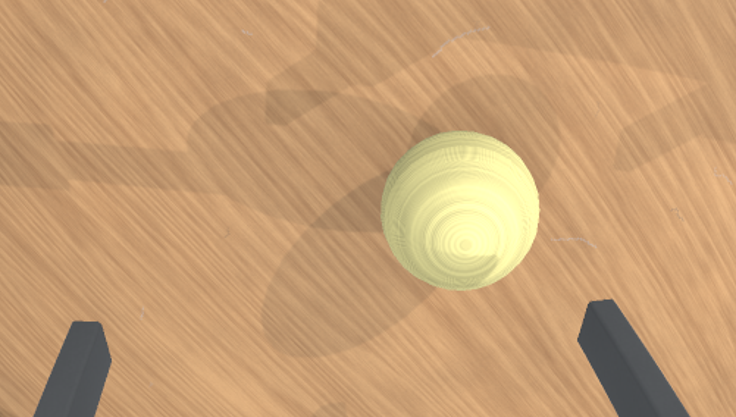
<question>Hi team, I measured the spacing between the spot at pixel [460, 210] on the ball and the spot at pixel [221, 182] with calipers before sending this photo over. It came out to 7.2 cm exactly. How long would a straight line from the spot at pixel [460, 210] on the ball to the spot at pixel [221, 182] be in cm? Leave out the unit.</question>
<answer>7.2</answer>
